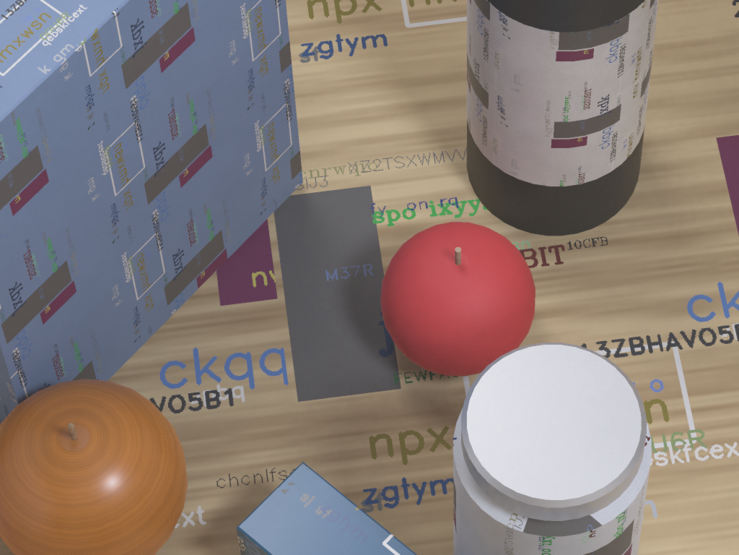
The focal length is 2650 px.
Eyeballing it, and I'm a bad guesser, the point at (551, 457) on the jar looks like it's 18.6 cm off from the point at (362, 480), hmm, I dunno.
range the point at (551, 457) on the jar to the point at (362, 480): 16.1 cm.
